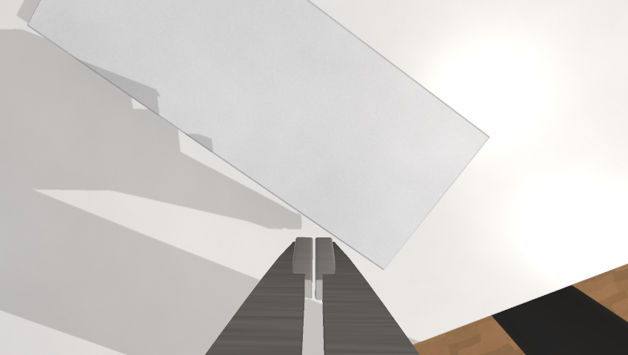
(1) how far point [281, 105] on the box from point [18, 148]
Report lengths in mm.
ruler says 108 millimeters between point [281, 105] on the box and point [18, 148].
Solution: 108 mm.
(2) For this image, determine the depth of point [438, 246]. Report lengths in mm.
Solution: Approx. 139 mm.
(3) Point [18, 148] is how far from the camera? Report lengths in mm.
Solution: Approx. 134 mm.
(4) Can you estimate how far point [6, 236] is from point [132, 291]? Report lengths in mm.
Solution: Approx. 55 mm.
